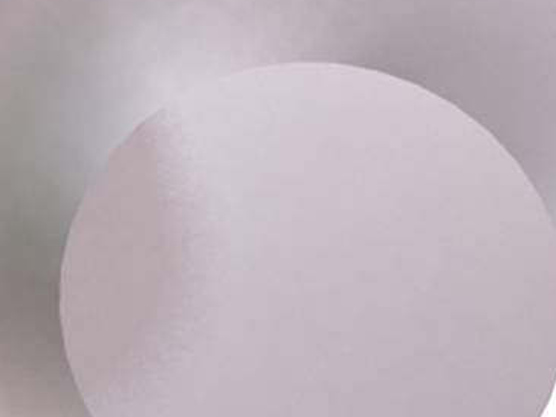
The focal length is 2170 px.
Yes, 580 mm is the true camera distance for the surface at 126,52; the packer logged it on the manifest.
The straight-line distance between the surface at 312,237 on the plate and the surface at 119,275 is 51 mm.
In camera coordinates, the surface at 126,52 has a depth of 580 mm.
